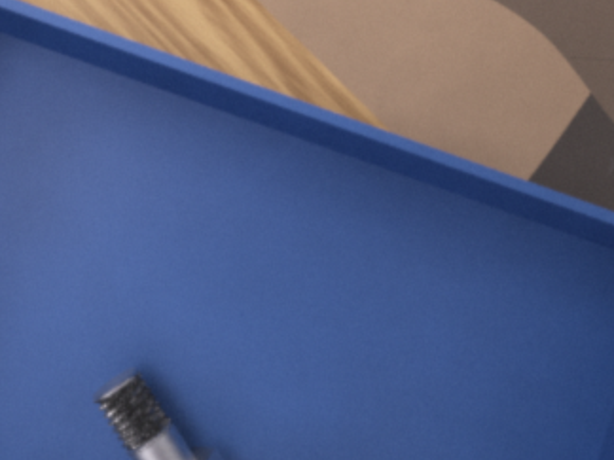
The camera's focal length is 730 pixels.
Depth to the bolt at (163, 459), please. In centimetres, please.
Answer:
20.8 cm.
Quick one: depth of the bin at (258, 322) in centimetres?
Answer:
23 cm.
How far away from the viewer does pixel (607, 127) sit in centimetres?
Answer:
25 cm.
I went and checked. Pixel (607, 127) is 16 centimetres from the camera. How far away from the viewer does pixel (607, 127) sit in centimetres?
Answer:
16 cm.
